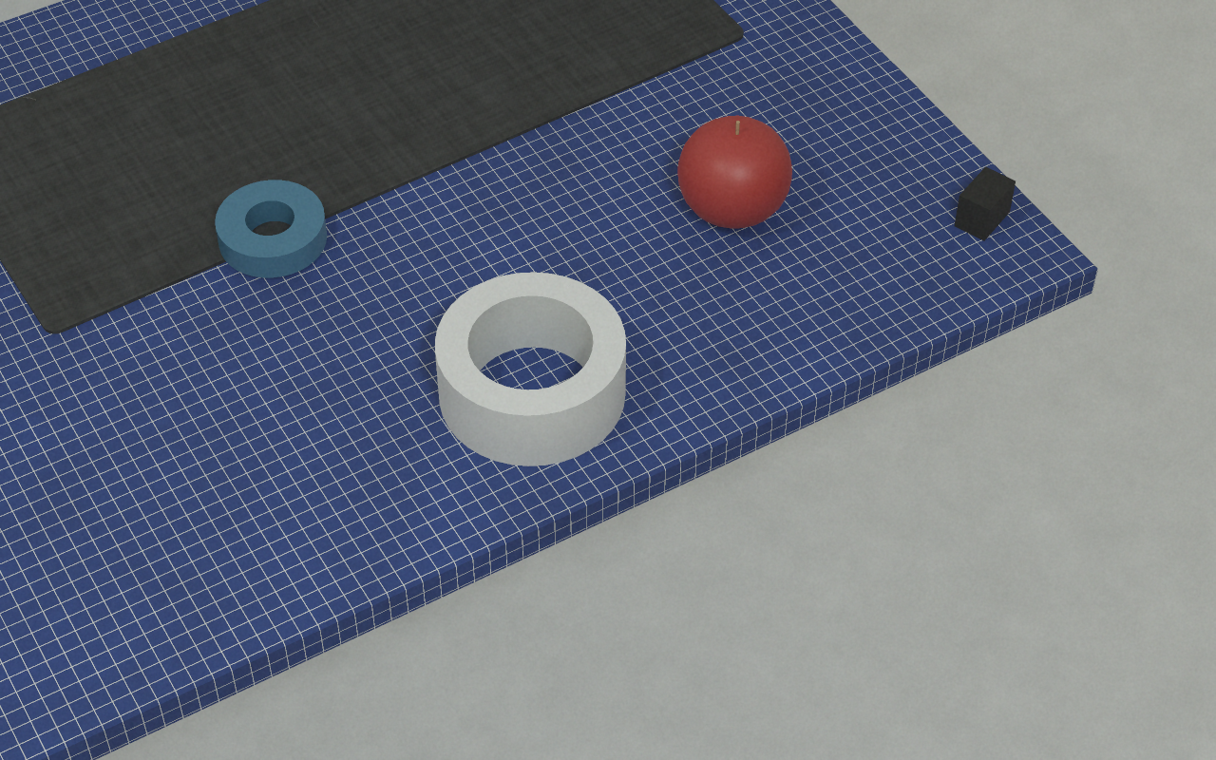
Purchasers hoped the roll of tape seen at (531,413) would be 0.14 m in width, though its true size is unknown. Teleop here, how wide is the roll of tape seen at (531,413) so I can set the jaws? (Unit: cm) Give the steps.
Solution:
Distance ≈ 137.8 cm
Endpoints: (437, 369), (625, 369)
Apparent size = 625 - 437 = 188 px
Focal length ≈ 2300 px
Actual size = distance × apparent size / focal length = 137.8 × 188 / 2300 = 11.3 cm
